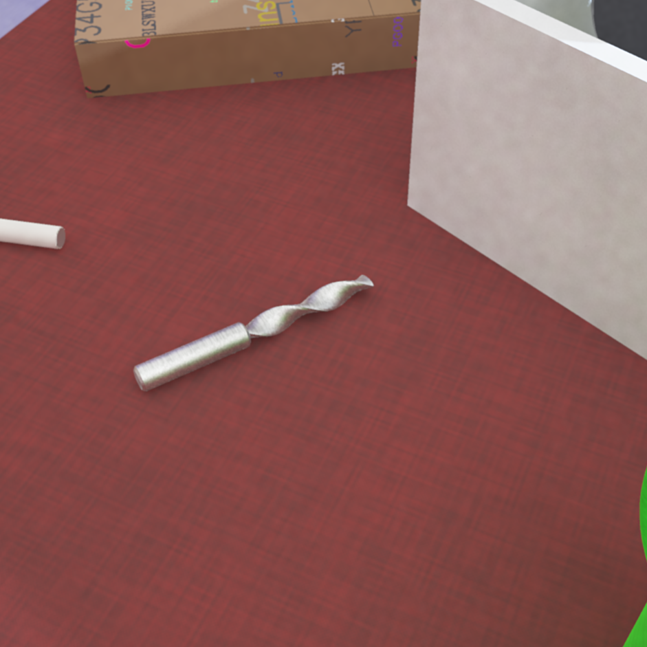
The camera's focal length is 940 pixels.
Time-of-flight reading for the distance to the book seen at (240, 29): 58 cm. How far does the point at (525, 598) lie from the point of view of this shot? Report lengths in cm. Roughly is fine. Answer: 37
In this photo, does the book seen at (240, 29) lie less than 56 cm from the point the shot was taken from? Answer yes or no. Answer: No
